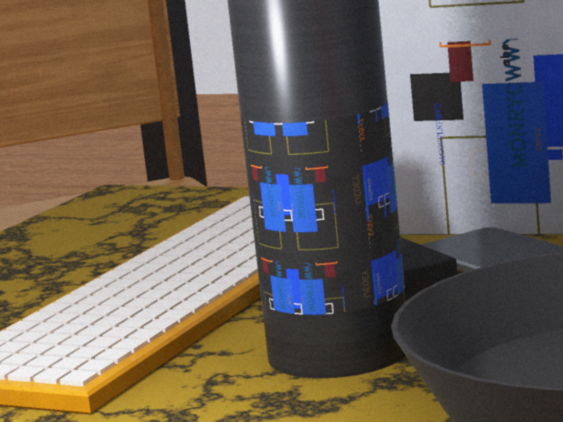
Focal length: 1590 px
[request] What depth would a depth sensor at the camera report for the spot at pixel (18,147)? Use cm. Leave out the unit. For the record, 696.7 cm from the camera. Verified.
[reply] 696.7
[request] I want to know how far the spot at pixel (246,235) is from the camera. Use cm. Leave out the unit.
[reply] 144.1
